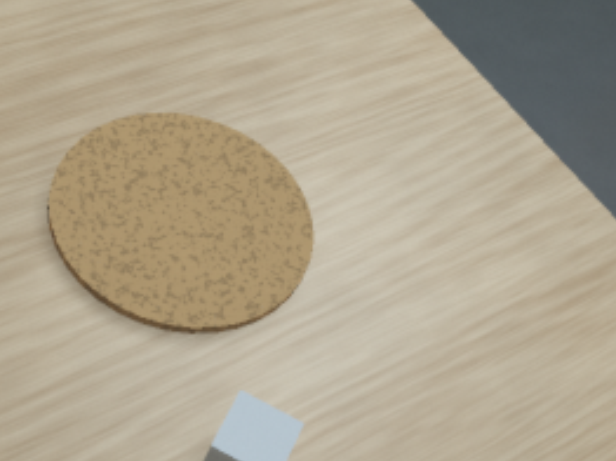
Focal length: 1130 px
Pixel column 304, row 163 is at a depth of 47.7 centimeters.
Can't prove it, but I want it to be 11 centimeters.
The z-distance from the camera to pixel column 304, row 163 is 47.7 centimeters.
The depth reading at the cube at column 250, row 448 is 36.2 centimeters.
